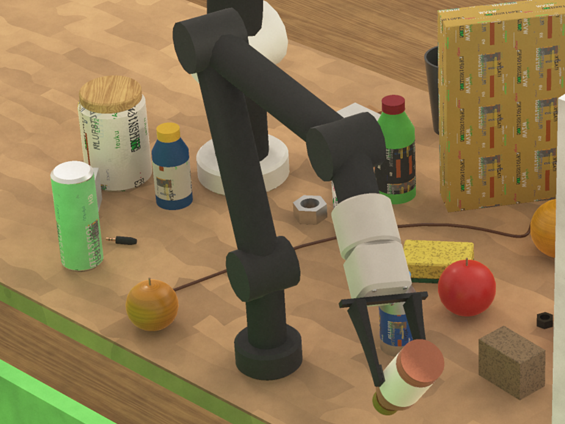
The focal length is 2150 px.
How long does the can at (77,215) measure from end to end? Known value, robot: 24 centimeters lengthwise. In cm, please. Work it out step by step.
Real size = 24.0 cm (your figure)
No estimate is needed, so the answer is 24.0 cm.
